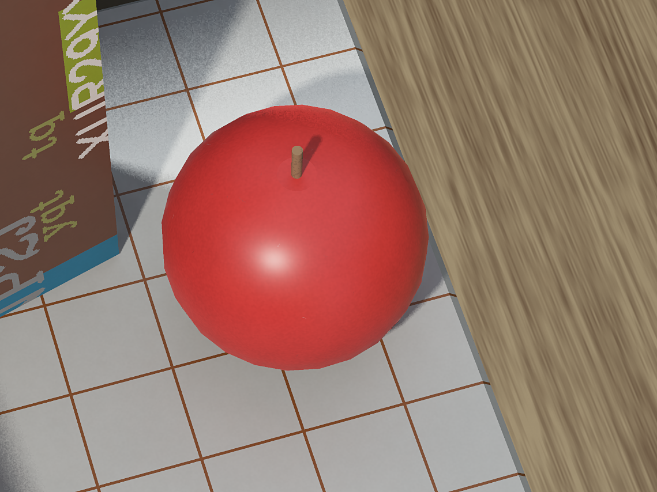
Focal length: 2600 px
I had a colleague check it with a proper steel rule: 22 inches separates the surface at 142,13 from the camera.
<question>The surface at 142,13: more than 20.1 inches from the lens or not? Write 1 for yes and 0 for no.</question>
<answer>1</answer>
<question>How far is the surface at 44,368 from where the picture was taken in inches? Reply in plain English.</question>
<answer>The camera sees the surface at 44,368 at a depth of 20.3 inches.</answer>
